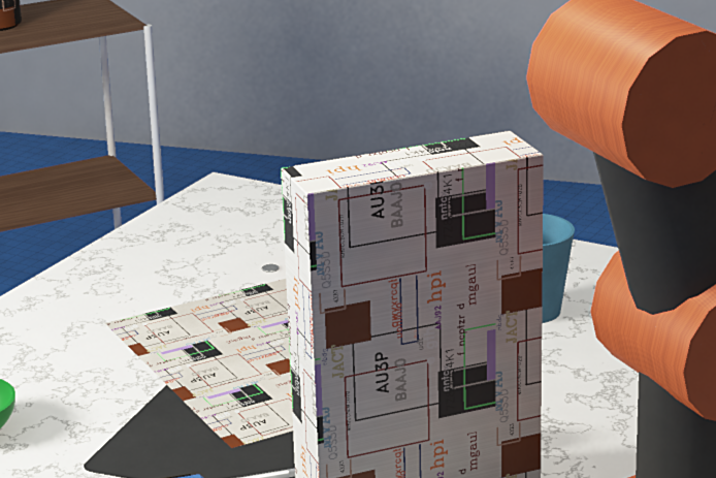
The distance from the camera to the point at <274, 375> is 1.8 meters.
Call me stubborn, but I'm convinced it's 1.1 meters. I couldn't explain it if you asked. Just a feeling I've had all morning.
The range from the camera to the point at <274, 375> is 1.8 meters.
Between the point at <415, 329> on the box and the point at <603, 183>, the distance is 0.2 meters.
